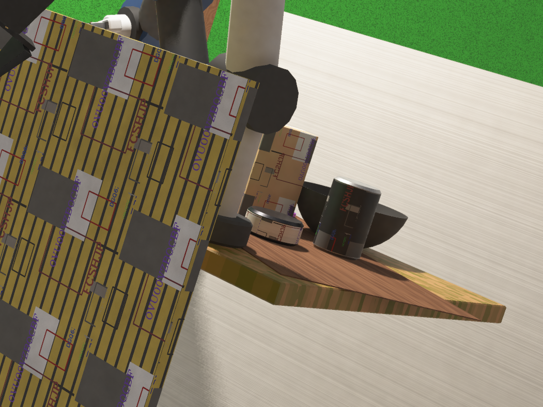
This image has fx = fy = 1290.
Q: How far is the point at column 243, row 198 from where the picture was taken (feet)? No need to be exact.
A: roughly 7 ft
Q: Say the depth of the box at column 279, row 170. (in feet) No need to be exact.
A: roughly 7 ft
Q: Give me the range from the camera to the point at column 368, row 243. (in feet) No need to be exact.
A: roughly 7 ft
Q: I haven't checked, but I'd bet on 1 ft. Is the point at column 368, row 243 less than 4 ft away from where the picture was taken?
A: no
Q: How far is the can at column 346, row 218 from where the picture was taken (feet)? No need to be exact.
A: roughly 6 ft
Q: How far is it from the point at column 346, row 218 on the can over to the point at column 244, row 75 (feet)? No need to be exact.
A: roughly 1 ft
